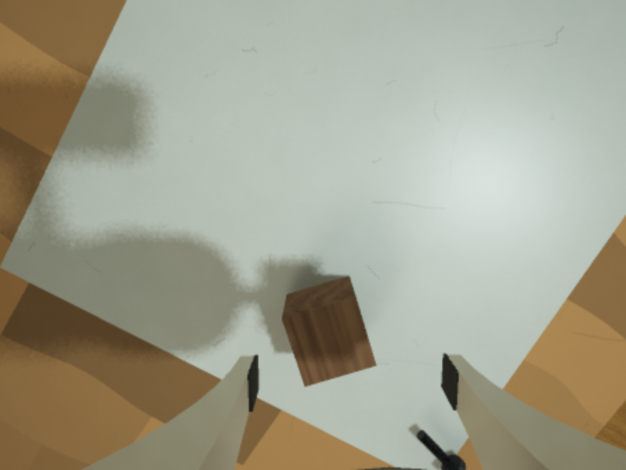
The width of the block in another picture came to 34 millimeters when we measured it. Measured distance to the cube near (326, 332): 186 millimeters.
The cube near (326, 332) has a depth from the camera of 186 millimeters.
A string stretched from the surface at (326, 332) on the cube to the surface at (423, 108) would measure 116 millimeters.
